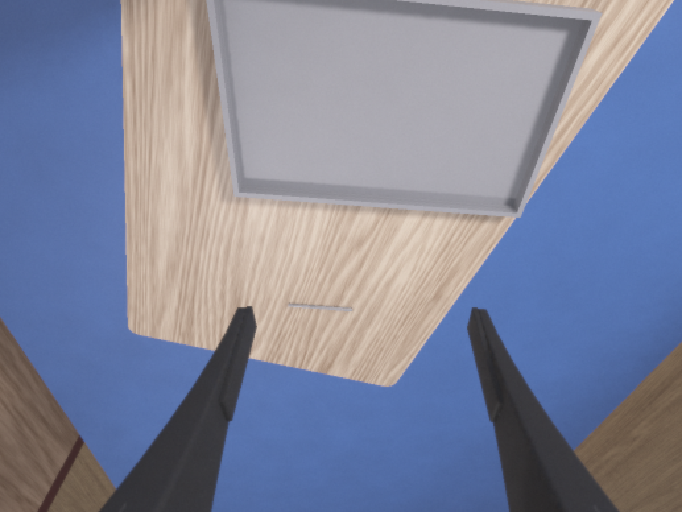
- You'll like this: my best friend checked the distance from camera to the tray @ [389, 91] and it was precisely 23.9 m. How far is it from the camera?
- That 23.9 m doesn't fit this picture. I'd estimate 23.9 cm.
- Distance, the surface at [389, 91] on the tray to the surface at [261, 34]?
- About 7.5 cm.
